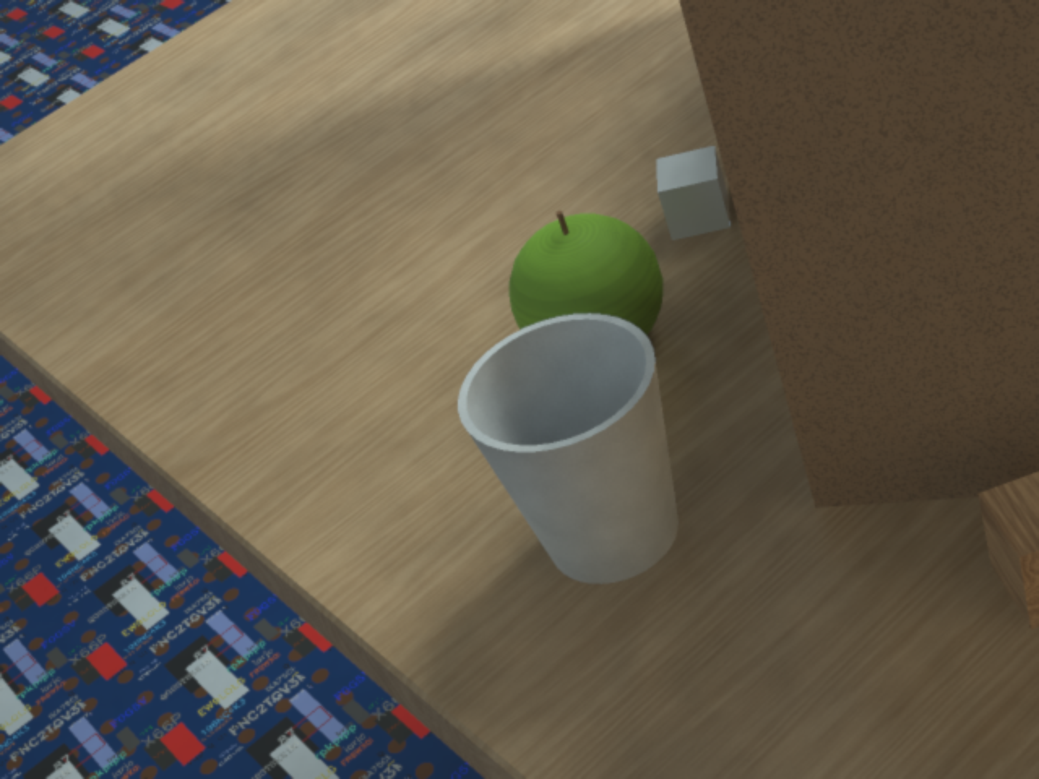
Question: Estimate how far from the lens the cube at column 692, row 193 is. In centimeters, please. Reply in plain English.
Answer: Maybe 71.8 cm.

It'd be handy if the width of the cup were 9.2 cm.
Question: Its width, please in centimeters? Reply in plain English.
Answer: The cup: about 6 cm.

